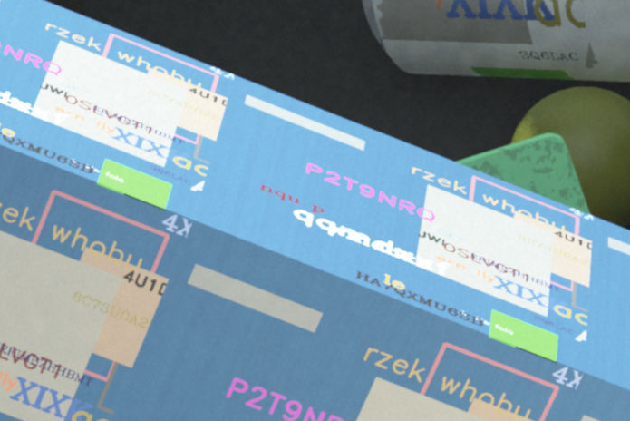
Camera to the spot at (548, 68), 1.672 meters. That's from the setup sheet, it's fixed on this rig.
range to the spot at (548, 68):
1.672 meters
